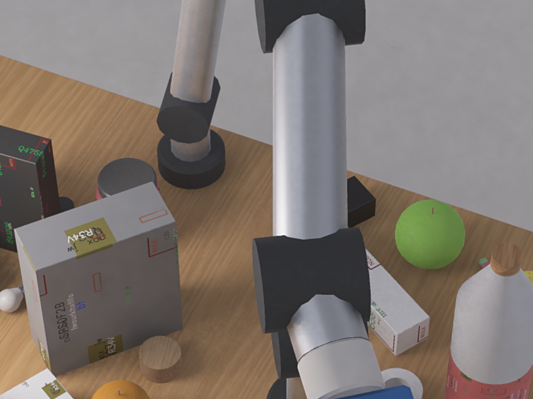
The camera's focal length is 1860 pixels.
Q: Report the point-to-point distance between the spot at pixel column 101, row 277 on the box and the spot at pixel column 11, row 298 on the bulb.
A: They're about 0.18 metres apart.
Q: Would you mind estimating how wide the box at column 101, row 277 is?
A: My estimate is 0.18 metres.
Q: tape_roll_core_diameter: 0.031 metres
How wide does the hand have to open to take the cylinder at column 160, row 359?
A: Close to 0.05 metres.
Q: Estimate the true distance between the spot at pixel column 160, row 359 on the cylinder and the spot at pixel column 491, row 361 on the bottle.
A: Estimated: 0.4 metres.
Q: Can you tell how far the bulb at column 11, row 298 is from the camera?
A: Looks like 2.13 metres.
